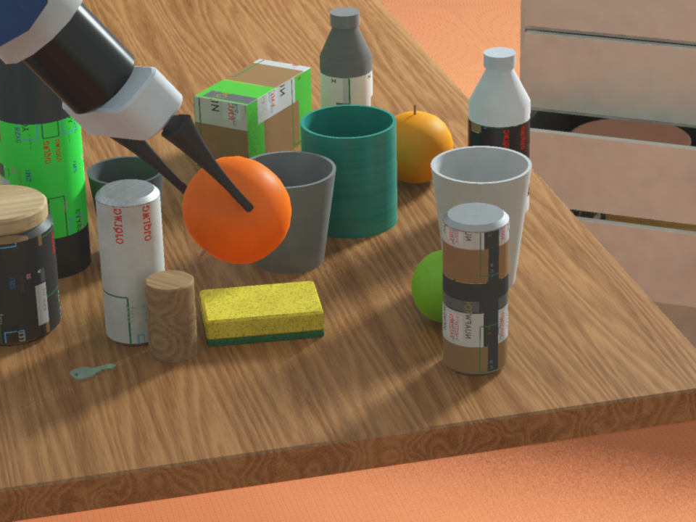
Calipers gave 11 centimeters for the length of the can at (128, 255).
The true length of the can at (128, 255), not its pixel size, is 11 centimeters.
